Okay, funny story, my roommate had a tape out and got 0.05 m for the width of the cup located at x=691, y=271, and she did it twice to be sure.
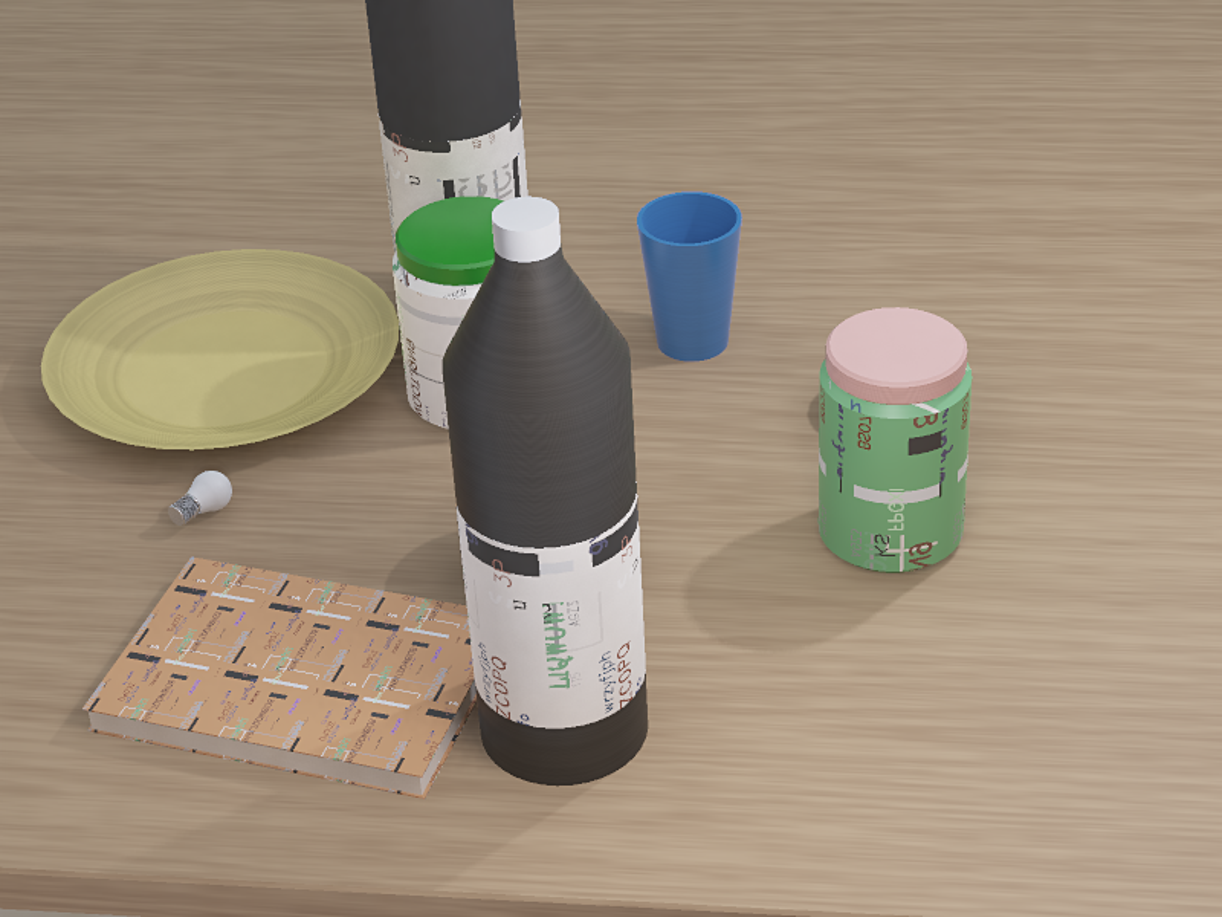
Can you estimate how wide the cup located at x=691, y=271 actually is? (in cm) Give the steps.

Actual size = 5.0 cm, as given
Answer: 5.0 cm
